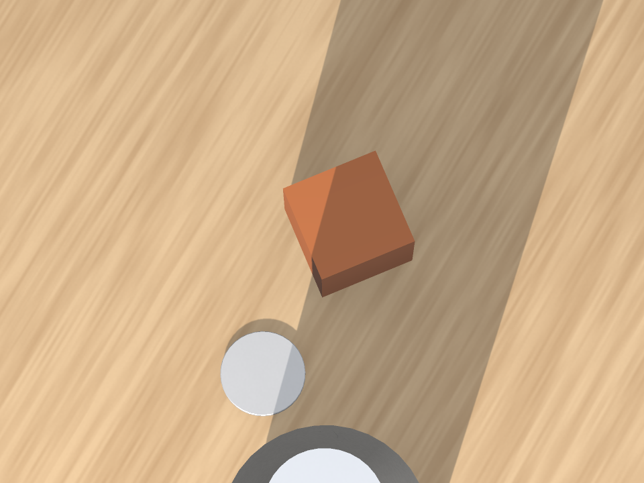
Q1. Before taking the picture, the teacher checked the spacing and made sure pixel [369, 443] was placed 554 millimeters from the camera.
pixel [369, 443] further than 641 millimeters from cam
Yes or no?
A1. no

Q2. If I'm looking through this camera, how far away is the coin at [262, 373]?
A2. about 644 millimeters

